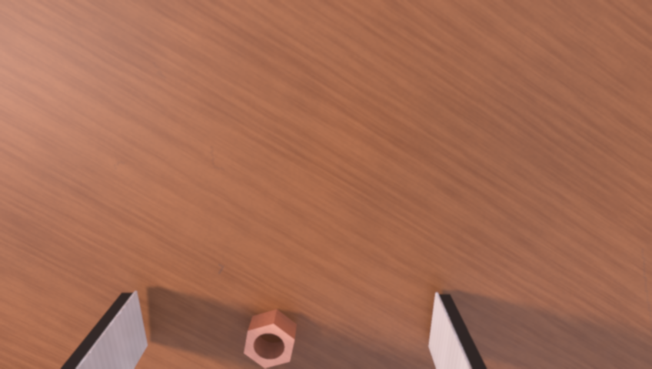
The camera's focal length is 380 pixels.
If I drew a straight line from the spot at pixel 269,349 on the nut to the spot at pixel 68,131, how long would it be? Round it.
8 cm
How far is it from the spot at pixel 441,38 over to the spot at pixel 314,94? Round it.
3 cm
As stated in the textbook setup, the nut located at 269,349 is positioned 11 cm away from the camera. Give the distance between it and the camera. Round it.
11 cm
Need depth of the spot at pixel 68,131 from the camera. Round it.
10 cm
